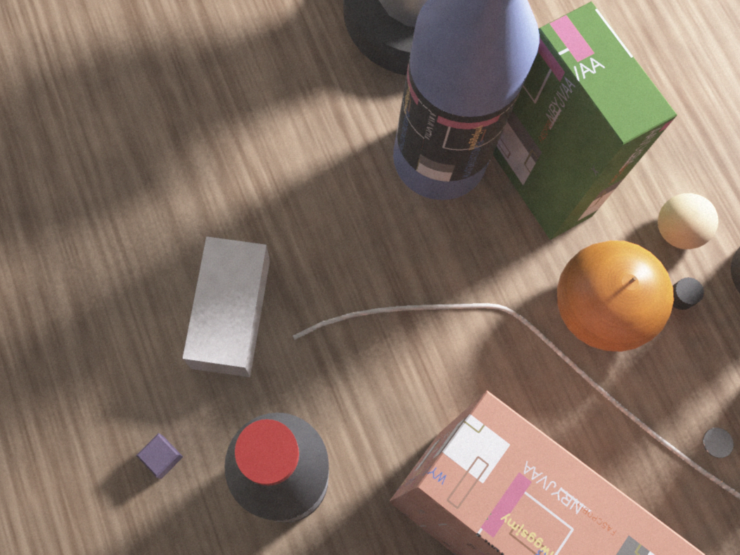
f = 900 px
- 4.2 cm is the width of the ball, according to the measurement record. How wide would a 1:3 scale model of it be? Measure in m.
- 0.014 m
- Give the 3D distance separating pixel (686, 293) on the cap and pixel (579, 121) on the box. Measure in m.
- approximately 0.193 m
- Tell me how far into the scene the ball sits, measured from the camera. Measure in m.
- approximately 0.669 m
